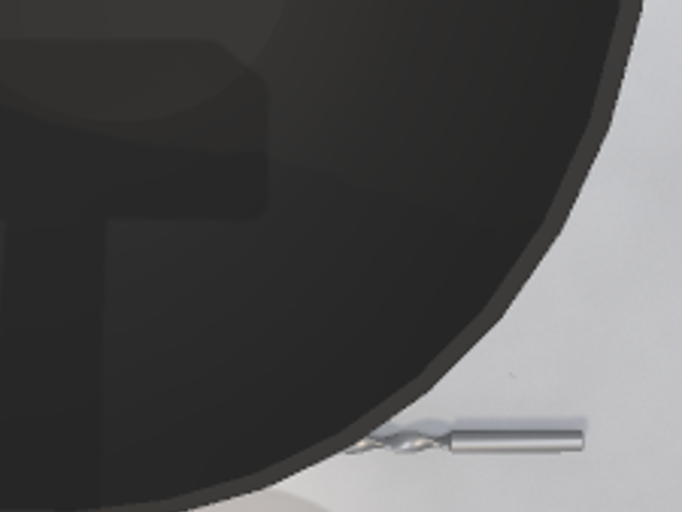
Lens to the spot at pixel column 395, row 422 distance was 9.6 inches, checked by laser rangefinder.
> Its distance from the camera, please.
9.6 inches
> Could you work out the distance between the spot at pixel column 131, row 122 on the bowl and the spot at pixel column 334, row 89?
1.8 inches
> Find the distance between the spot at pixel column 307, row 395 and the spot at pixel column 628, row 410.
3.7 inches
